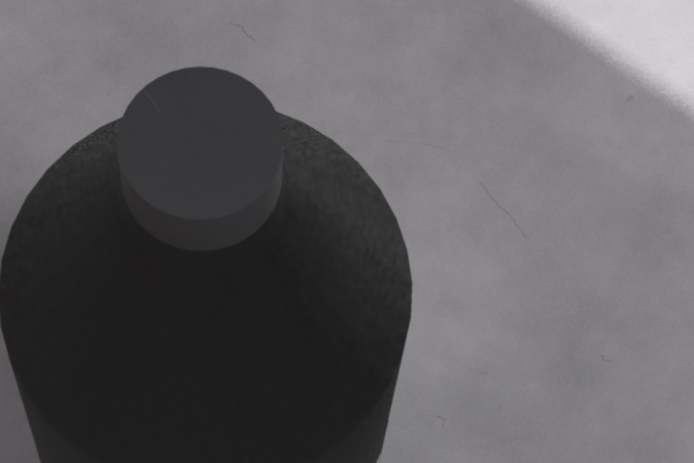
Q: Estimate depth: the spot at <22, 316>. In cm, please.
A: Roughly 46.7 cm from the viewpoint.
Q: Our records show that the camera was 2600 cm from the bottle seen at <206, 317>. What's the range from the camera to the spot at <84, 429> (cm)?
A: Looks like 46.3 cm.
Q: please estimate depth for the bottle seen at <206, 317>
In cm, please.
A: 2600 cm can't be right. It looks like about 43.4 cm.
